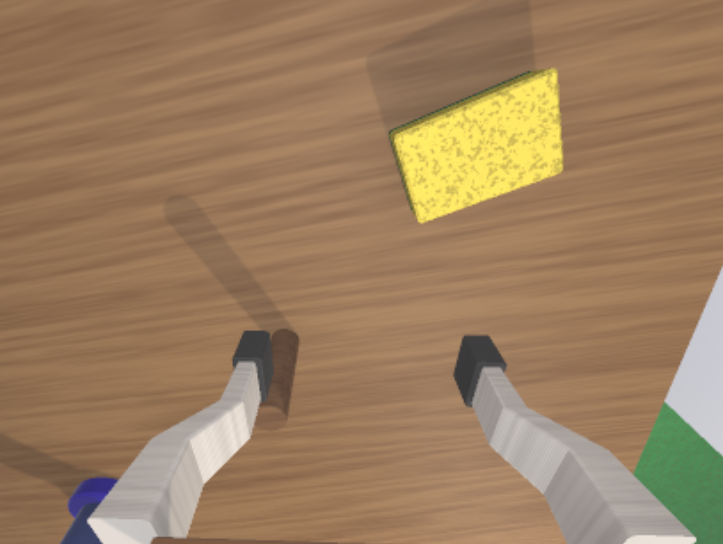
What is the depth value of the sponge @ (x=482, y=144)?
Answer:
about 19 cm
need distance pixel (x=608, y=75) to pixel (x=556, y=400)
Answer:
about 28 cm
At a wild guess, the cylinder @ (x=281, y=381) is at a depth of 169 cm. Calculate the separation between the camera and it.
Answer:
about 23 cm
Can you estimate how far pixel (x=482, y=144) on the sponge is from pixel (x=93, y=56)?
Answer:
about 23 cm
